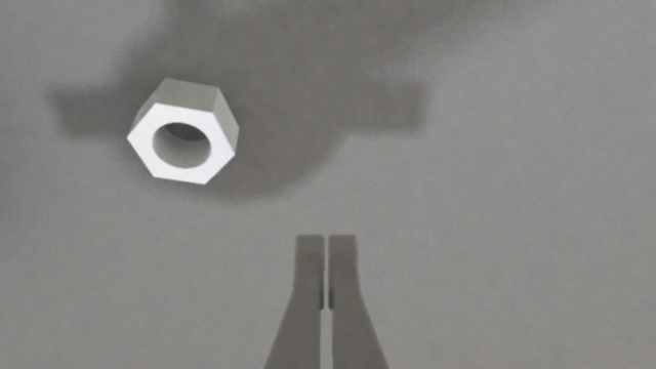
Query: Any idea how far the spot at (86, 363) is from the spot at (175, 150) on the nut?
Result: Straight-line distance, the spot at (175, 150) on the nut to the spot at (86, 363): 17.9cm.
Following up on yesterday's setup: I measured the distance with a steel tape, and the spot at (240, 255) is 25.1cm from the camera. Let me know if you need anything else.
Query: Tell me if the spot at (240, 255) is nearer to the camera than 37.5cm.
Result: yes
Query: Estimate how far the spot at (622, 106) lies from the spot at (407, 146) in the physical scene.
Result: From the spot at (407, 146) to the spot at (622, 106) it is 8.2cm.
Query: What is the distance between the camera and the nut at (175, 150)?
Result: The camera depth at the nut at (175, 150) is 20cm.
